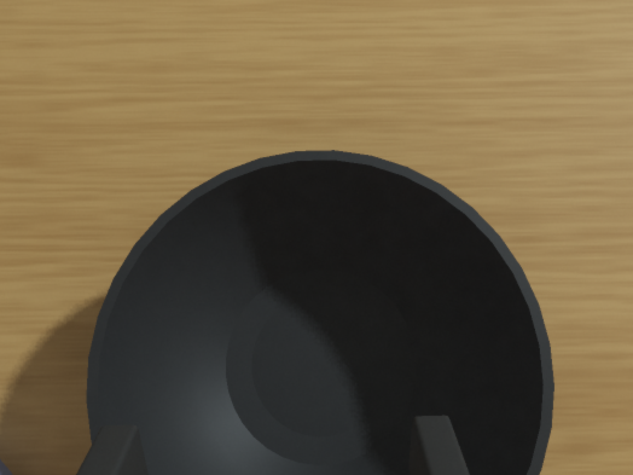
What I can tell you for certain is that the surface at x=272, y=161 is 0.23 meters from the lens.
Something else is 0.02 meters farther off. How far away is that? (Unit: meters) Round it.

It works out to 0.25 meters.

